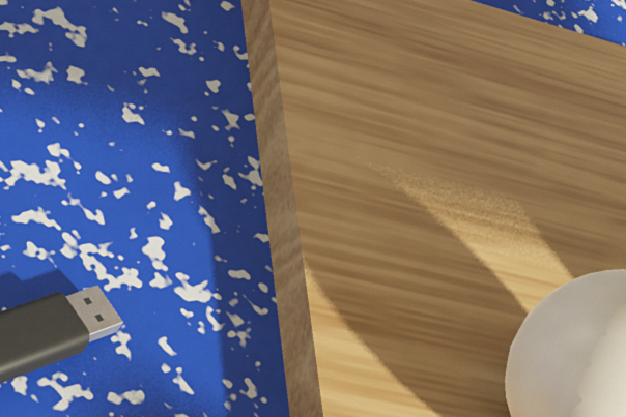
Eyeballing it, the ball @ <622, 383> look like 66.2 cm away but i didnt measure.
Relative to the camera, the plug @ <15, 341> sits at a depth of 42.7 cm.
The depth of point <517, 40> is 58.4 cm.
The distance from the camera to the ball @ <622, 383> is 43.5 cm.
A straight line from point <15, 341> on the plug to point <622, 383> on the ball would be 14.3 cm long.
